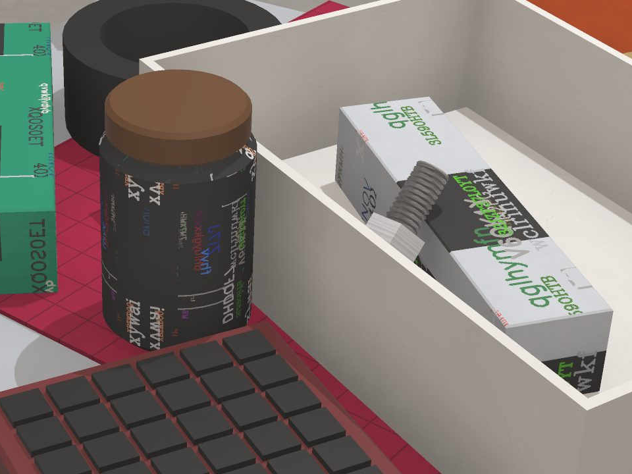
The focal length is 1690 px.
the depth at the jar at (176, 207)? 65.4 cm
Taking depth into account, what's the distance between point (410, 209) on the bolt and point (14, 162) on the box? 17.7 cm
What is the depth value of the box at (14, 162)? 74.2 cm
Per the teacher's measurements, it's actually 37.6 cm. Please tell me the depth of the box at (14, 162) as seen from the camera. 37.6 cm
